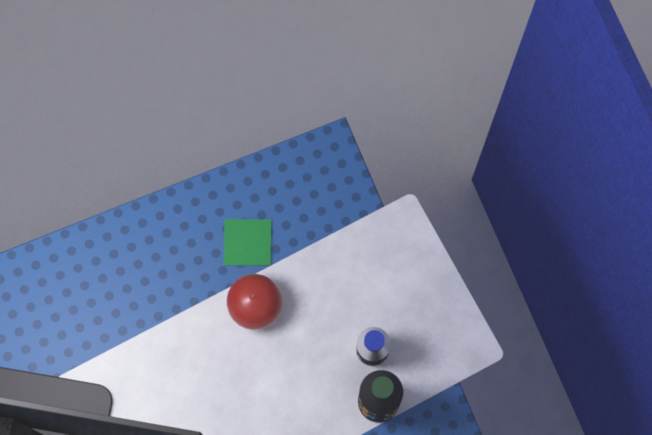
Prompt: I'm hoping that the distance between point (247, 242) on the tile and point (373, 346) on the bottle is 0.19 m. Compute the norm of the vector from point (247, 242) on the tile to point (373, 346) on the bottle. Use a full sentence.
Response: The 3D distance between point (247, 242) on the tile and point (373, 346) on the bottle comes to 0.28 m.

